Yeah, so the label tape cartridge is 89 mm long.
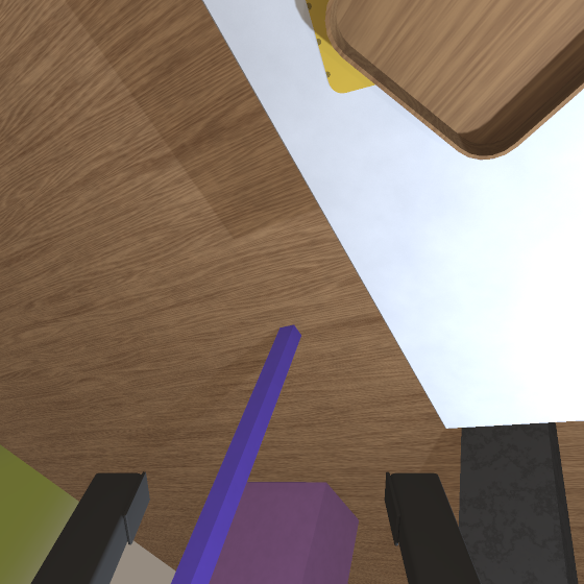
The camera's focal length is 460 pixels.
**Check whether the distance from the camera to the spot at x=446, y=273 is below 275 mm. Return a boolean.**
False

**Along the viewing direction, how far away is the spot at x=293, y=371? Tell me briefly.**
It's about 2102 mm away.

